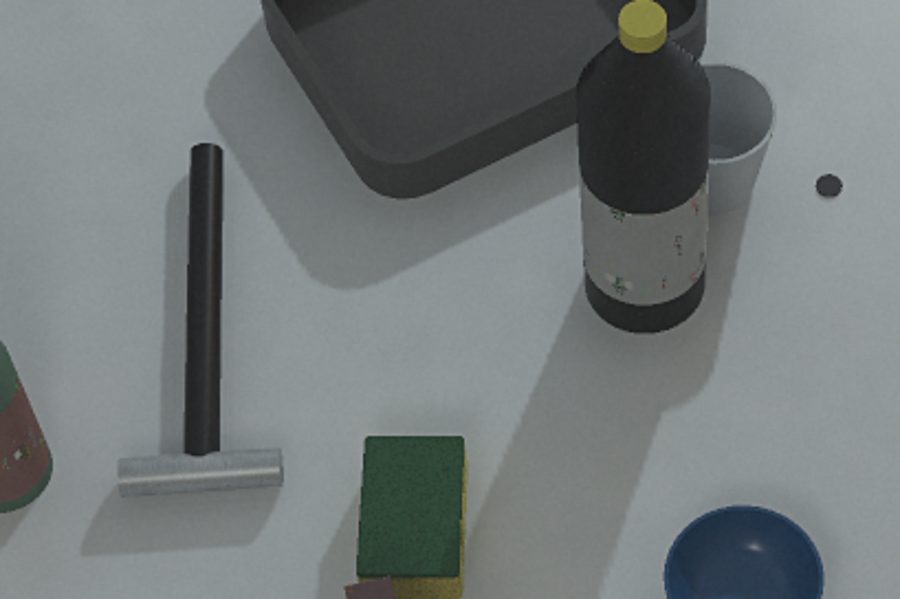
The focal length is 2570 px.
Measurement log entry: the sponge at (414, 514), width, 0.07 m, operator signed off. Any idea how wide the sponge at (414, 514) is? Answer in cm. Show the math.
Actual span: about 7.0 cm (given)
No estimate is needed, so the answer is 7.0 cm.
